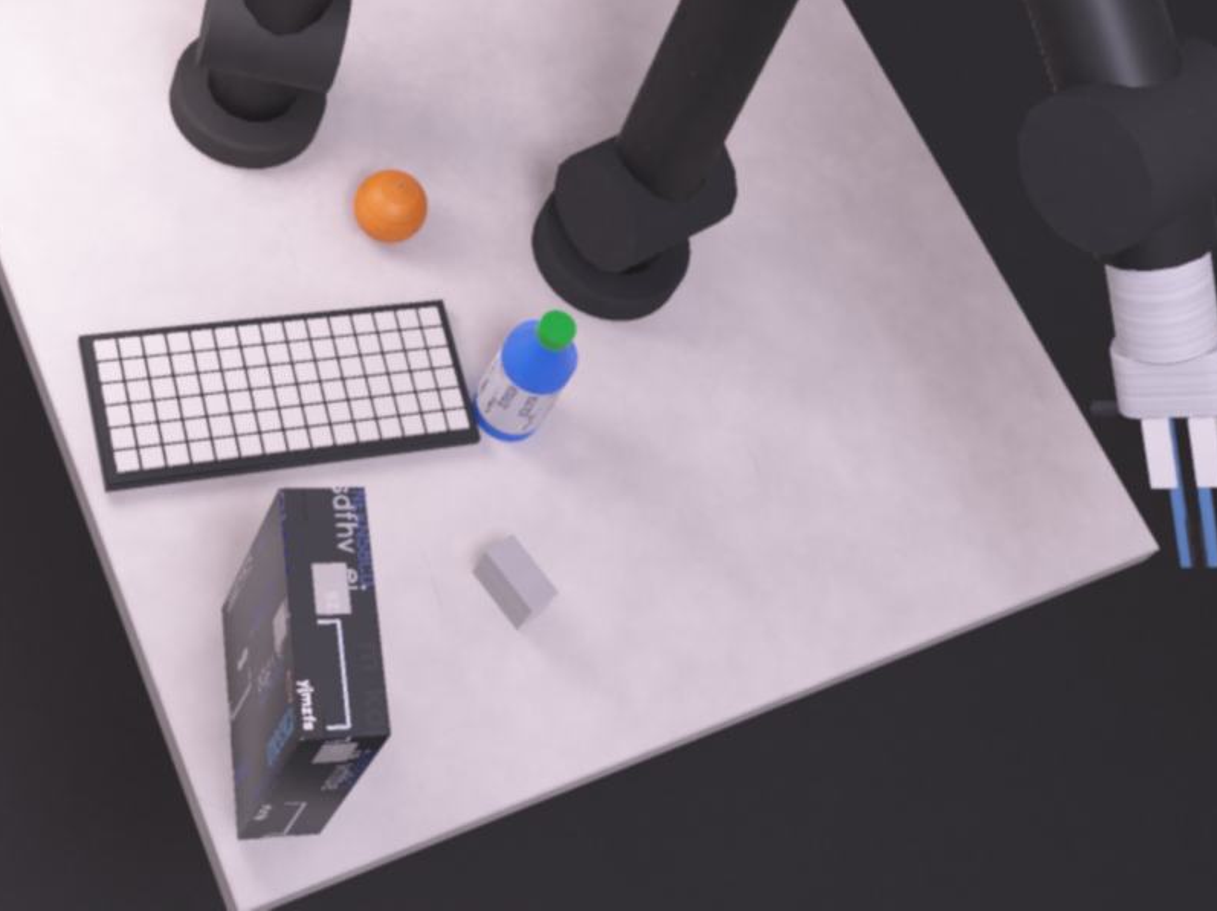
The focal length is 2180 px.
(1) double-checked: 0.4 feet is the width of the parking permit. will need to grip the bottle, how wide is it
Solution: About 0.2 feet
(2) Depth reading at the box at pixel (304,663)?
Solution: About 4.6 feet
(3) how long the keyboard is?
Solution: About 1 foot
